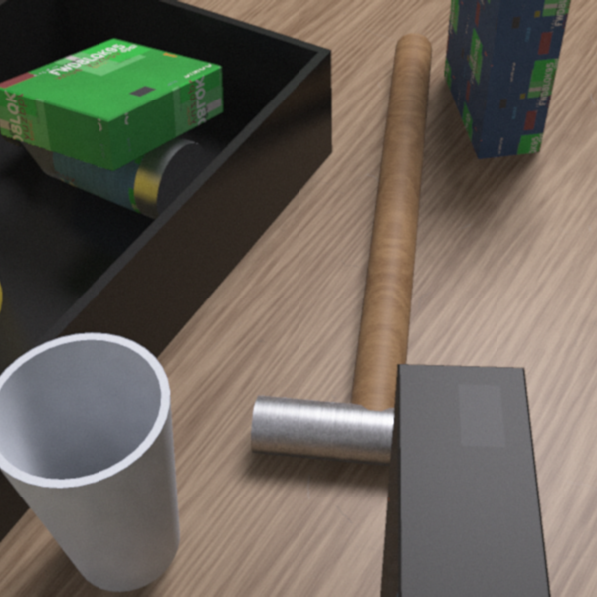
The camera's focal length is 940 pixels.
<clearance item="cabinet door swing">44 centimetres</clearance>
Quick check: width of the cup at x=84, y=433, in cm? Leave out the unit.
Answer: 6.3
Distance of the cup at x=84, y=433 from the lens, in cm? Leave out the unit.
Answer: 38.8
